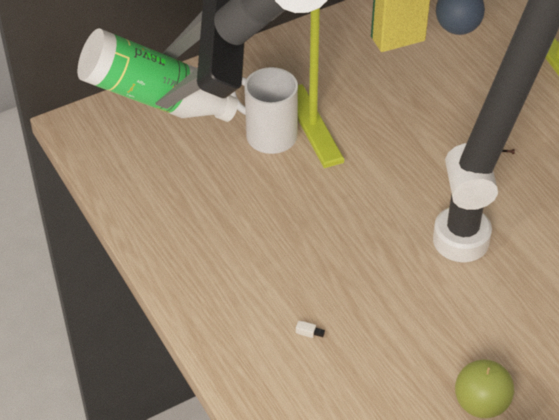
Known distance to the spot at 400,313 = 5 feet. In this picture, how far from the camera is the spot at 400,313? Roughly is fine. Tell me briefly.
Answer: You said it's 5 feet.
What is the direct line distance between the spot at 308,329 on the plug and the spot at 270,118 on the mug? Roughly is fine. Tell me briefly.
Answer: Straight line: 1 foot.
